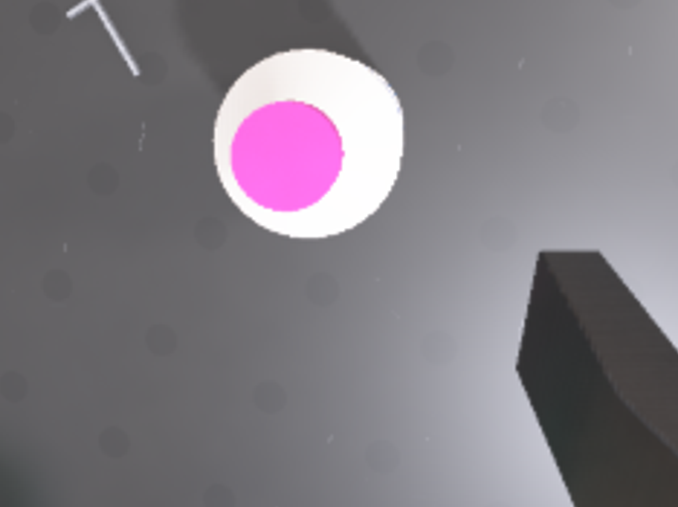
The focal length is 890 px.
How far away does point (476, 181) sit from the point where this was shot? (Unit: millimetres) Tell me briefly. It's roughly 399 mm from the lens.
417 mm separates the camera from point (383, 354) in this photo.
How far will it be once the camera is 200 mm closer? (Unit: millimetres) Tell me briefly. That comes to 217 mm.
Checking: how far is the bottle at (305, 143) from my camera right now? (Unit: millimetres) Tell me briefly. The camera is 235 mm from the bottle at (305, 143).
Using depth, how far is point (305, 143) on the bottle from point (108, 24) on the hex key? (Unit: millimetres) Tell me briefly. 201 mm
